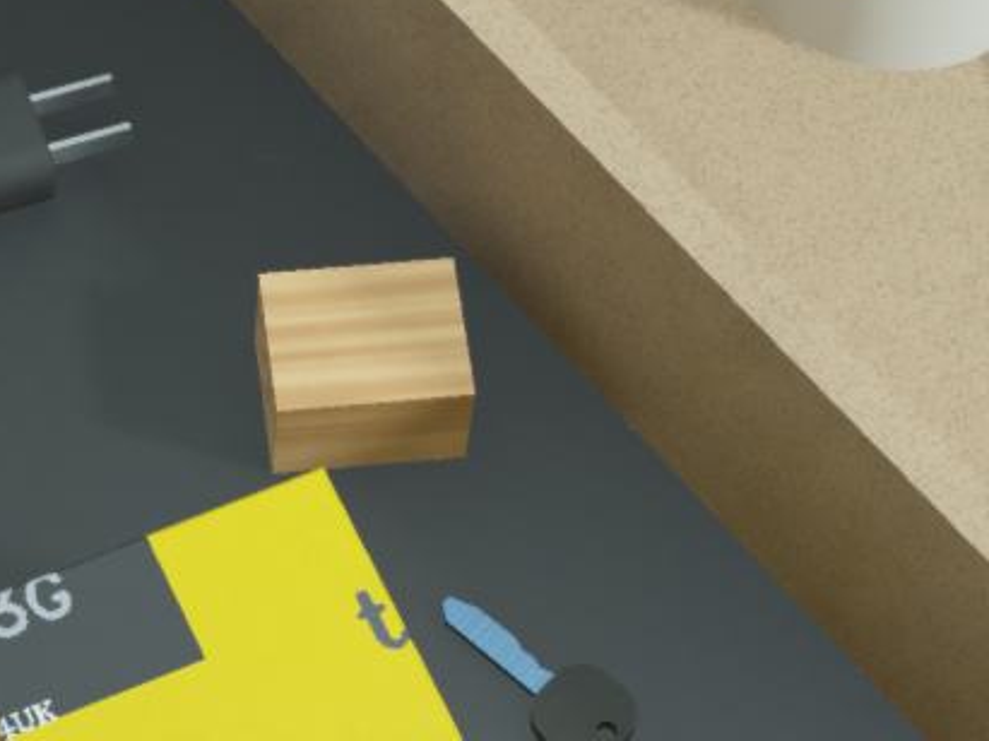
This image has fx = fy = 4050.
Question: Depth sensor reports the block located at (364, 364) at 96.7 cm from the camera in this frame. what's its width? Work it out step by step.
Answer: Distance ~ 96.7 cm (as stated)
Endpoints: (261, 374), (467, 356)
Span in pixels = sqrt((467 - 261)**2 + (374 - 356)**2) = 207 px
True span = distance * span in pixels / focal length = 96.7 * 207 / 4050 = 4.9 cm
